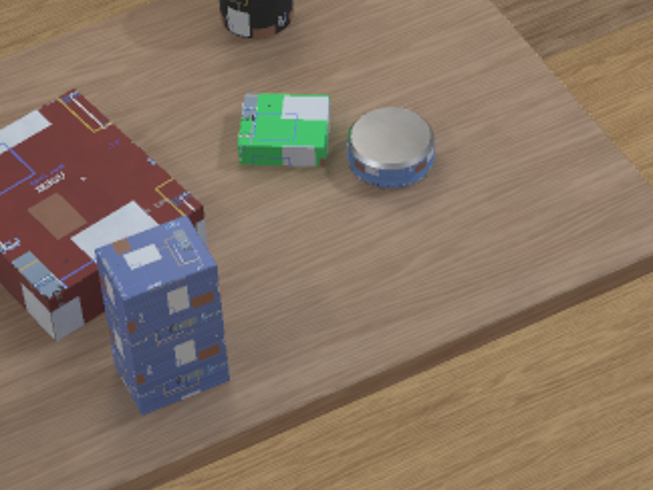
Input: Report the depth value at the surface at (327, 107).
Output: ~210 cm
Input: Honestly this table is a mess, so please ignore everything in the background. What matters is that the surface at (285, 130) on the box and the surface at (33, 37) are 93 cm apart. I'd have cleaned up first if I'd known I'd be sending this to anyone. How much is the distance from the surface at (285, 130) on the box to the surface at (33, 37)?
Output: 93 cm
